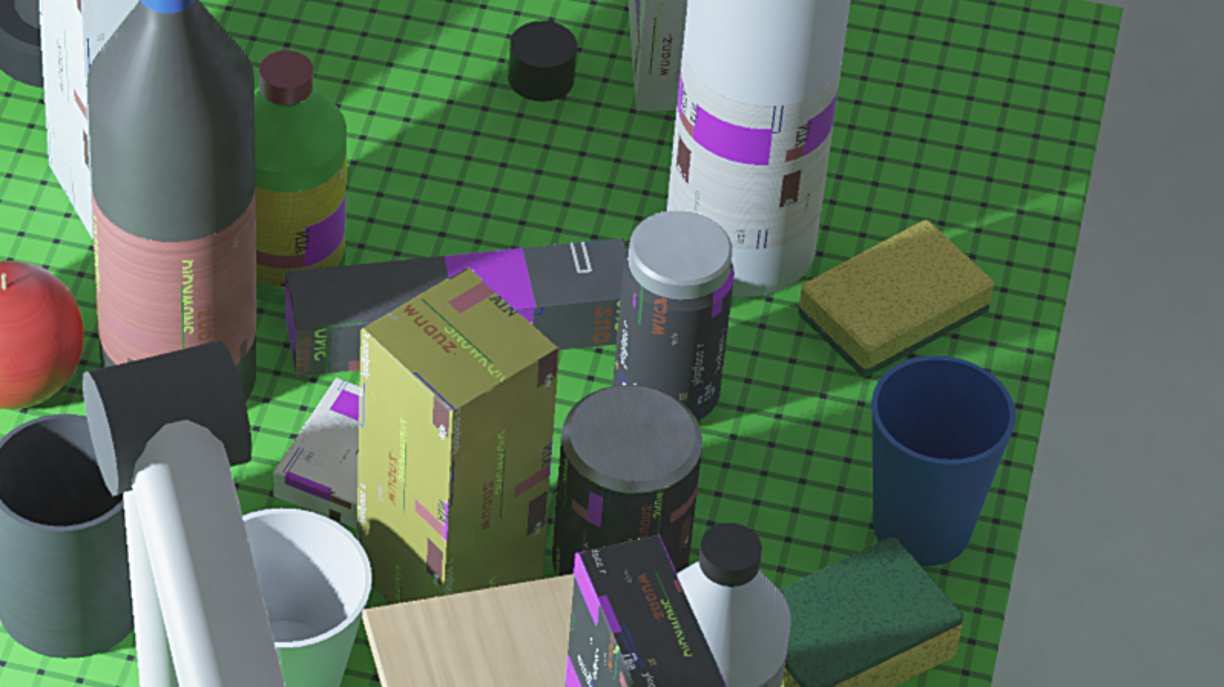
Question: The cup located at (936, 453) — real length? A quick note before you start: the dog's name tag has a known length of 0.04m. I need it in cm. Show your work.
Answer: Distance from the camera ~ 221.6 cm
Edges: (943, 356), (943, 563)
Apparent size = 563 - 356 = 207 px
Focal length ~ 4120 px
True size = distance from the camera * apparent size / focal length = 221.6 * 207 / 4120 = 11.1 cm
